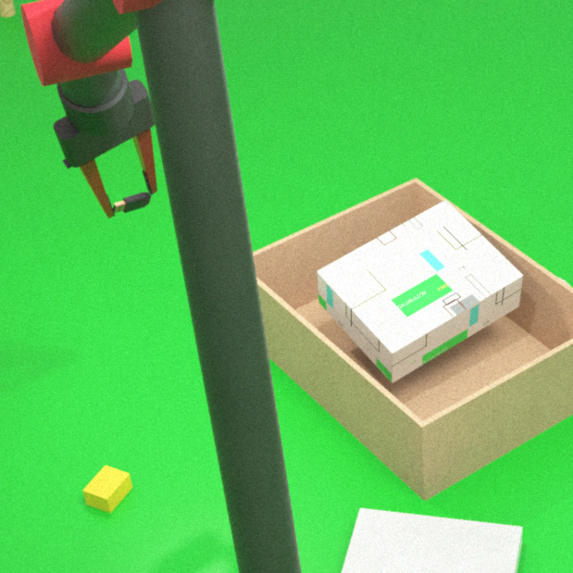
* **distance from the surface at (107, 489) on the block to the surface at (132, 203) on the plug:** 0.36 metres.
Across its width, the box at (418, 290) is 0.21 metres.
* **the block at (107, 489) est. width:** 0.05 metres.
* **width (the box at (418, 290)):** 0.21 metres.
